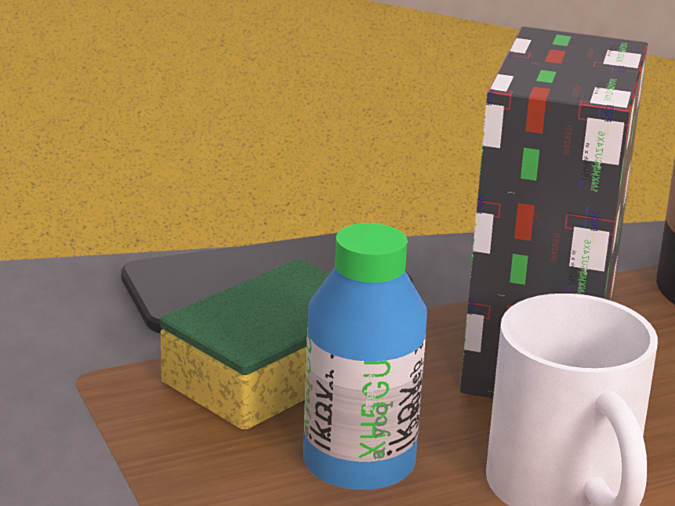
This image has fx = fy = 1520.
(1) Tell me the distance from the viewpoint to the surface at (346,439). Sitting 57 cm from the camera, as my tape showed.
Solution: 57 cm
